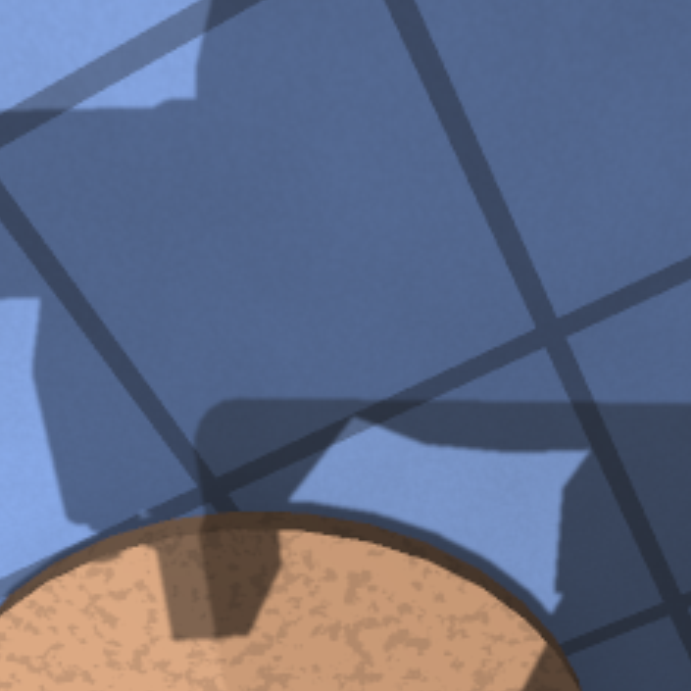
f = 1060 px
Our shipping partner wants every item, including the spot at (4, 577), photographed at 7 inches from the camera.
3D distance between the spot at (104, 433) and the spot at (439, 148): 2 inches
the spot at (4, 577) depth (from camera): 5.3 inches
